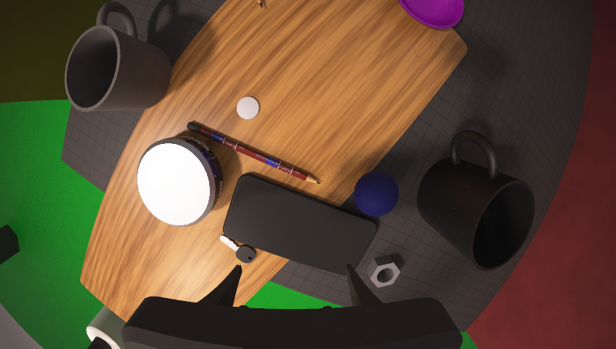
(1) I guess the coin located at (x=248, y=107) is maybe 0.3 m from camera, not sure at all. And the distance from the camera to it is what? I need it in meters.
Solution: Approximately 0.22 m.
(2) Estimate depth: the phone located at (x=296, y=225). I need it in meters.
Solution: Somewhere near 0.244 m.
